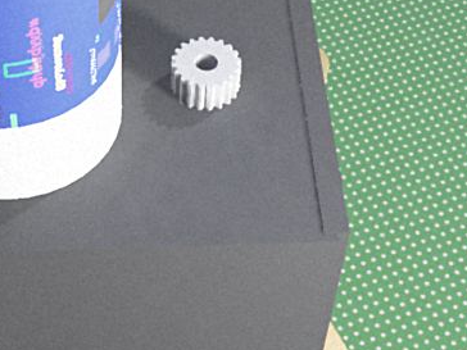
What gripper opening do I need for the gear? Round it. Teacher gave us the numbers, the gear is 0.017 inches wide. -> It looks closer to 1 inch, so I'd double-check that 0.017 inches.
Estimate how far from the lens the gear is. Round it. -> Depth: 21 inches.
